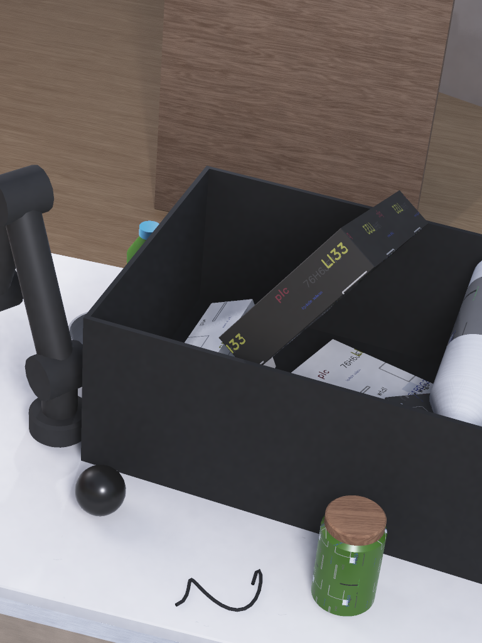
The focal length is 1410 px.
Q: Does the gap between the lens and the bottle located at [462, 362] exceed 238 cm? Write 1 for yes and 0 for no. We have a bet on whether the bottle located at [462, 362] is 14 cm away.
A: 0
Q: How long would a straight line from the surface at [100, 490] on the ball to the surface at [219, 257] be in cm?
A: 49 cm
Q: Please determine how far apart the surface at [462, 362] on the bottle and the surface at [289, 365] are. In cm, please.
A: 34 cm
